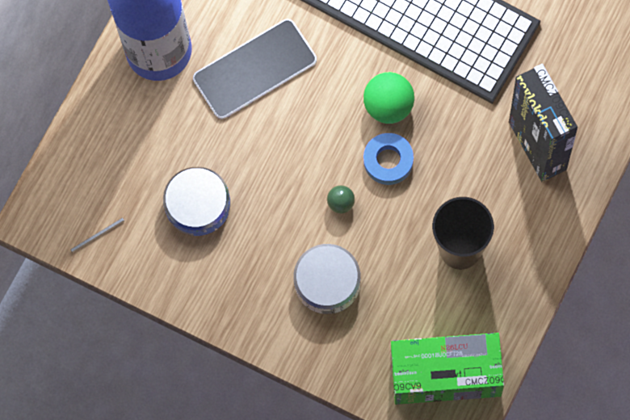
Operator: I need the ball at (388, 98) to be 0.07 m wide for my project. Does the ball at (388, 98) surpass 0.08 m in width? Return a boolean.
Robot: False
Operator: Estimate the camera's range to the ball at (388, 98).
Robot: I'd estimate 2.95 m.
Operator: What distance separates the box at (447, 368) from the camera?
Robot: It's 2.83 m away.
